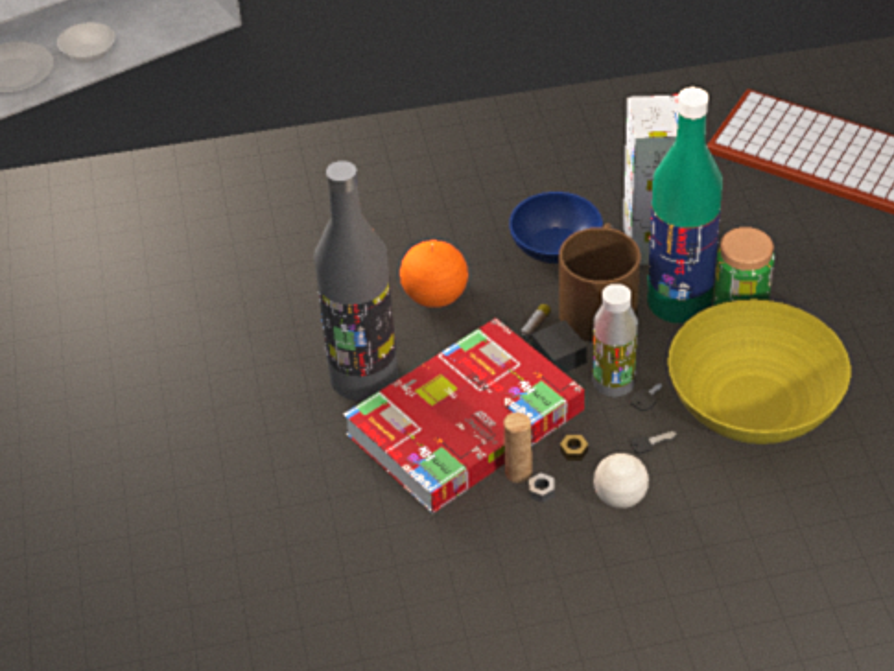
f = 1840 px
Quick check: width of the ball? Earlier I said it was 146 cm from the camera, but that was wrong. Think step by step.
Depth ≈ 189.5 cm
Edge pixels: (602, 461), (640, 499)
Size in pixels = √((640 − 602)² + (499 − 461)²) = 54 px
True size = depth × size in pixels / focal length = 189.5 × 54 / 1840 = 5.6 cm
